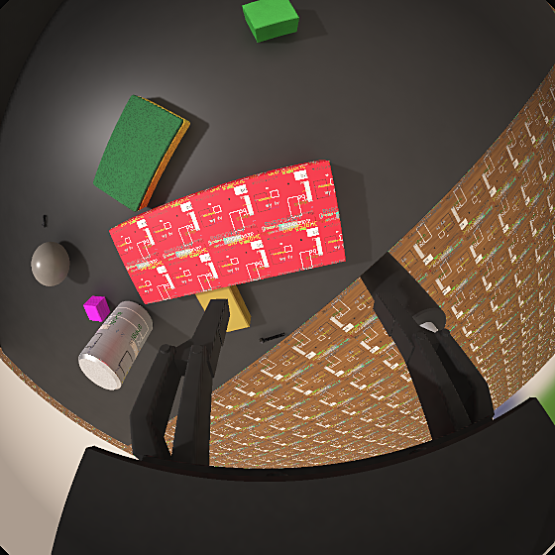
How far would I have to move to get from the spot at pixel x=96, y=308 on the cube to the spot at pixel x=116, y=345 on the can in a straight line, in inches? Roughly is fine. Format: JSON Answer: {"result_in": 4}
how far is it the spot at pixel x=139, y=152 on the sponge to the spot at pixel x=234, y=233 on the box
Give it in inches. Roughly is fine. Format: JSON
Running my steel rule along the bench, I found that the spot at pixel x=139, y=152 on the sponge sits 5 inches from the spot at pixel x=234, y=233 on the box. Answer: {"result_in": 5}
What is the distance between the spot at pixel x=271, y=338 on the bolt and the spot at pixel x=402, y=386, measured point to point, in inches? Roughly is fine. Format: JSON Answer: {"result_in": 66}
